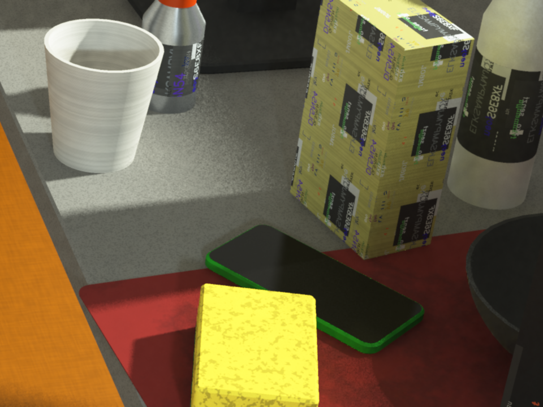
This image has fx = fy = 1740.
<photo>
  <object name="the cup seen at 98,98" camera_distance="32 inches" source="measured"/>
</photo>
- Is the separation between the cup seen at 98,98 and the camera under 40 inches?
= yes
